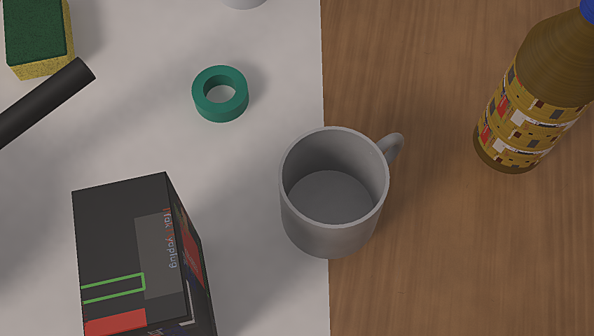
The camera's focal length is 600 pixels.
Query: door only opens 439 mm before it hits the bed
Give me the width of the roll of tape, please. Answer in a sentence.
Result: It's about 52 mm across.
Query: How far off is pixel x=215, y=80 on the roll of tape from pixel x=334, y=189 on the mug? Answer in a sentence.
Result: It's about 162 mm.
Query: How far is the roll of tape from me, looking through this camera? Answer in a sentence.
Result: The roll of tape sits about 591 mm away.
